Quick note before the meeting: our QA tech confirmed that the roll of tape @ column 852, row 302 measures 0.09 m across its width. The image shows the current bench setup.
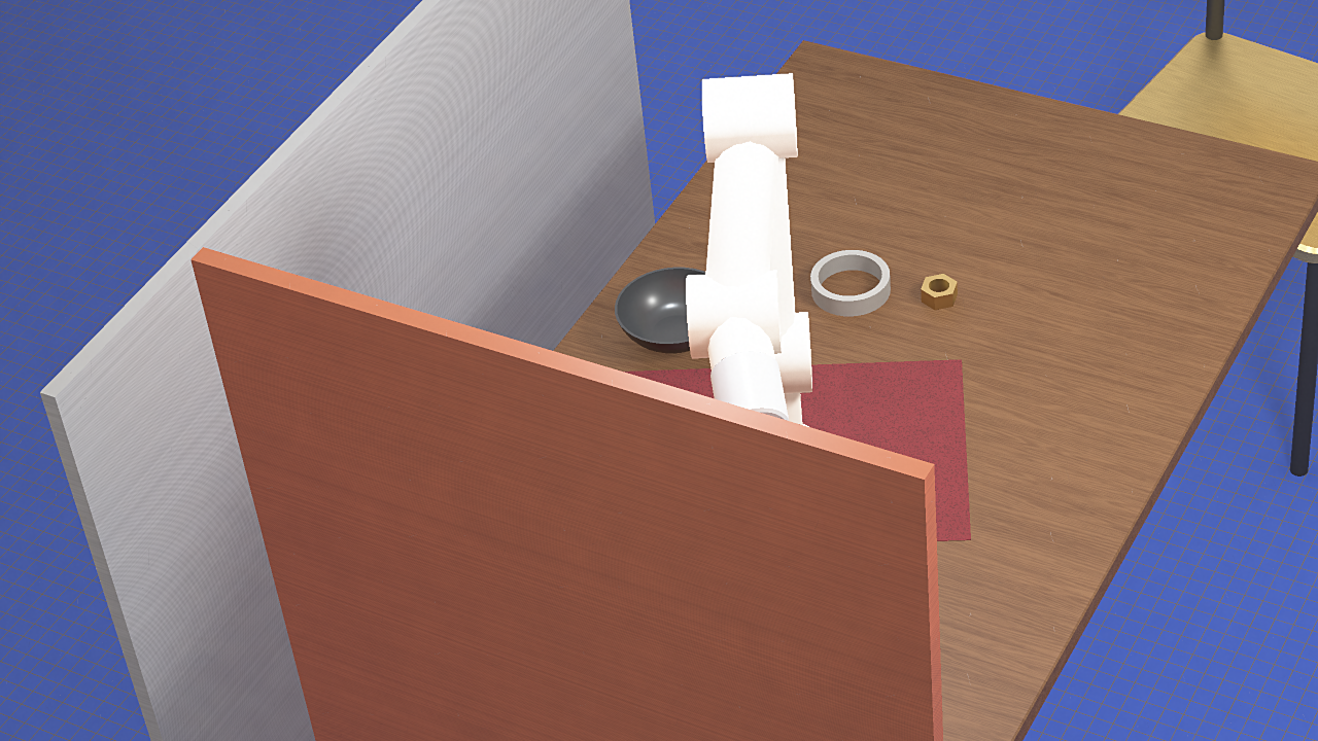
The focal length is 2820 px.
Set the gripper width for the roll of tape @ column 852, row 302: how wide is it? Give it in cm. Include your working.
True size ≈ 9.0 cm, as given
There's nothing to calculate: the width is 9.0 cm.
